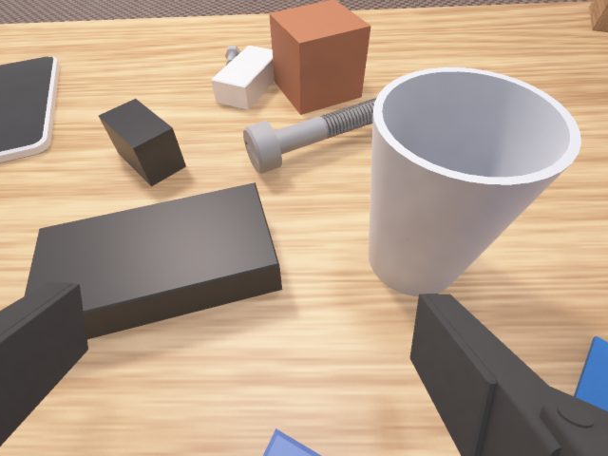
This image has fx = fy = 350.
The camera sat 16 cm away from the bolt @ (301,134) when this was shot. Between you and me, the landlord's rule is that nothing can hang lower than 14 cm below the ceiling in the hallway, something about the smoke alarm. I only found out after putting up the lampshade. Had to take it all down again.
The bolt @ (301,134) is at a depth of 16 cm.
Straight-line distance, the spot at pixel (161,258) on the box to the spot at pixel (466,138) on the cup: 10 cm.
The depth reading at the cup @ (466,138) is 11 cm.
